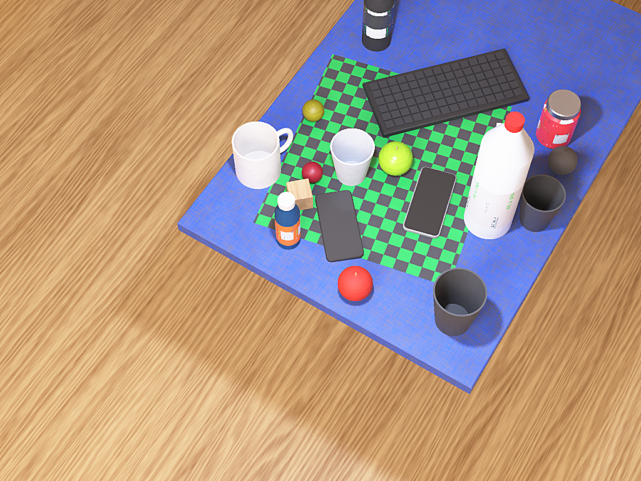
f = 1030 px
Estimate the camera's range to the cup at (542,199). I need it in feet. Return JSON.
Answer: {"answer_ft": 6.2}
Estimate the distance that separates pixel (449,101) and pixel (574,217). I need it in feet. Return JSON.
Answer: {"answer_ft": 3.1}
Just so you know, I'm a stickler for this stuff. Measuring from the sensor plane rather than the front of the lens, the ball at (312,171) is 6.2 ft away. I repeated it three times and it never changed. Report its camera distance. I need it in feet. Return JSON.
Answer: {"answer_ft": 6.2}
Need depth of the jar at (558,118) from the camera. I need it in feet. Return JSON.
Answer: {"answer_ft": 6.1}
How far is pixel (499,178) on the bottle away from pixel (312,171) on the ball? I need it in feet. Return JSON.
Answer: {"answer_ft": 1.2}
